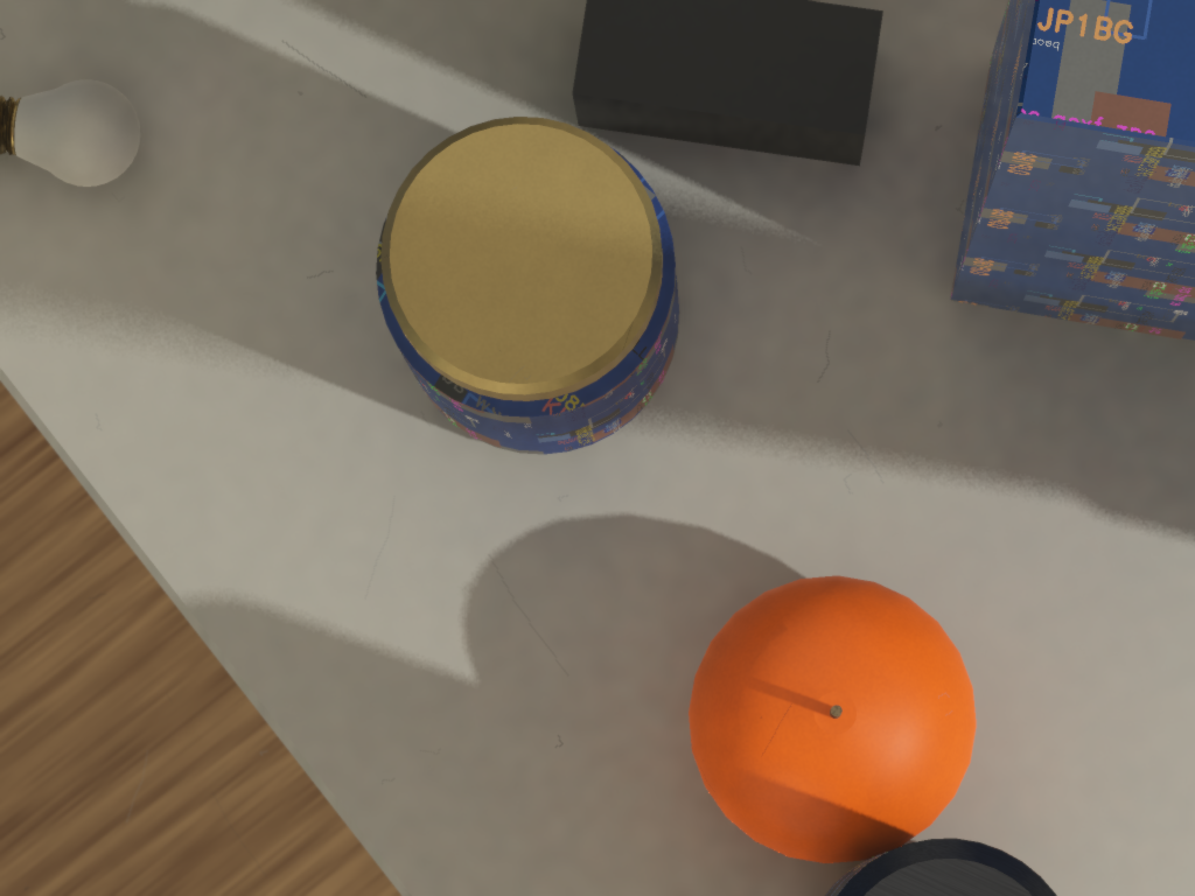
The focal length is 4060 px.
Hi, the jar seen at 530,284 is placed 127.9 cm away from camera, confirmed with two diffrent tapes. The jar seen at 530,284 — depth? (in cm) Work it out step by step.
Depth ~ 127.9 cm (given)
So the depth is 127.9 cm.
